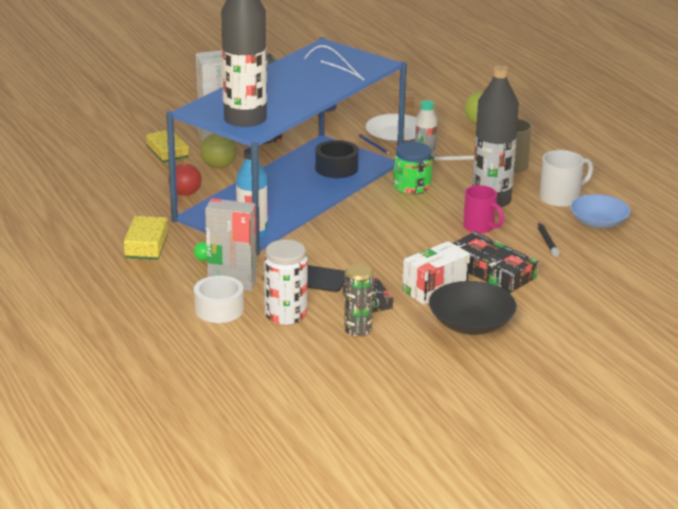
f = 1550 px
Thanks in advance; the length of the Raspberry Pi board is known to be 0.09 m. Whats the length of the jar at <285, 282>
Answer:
0.16 m
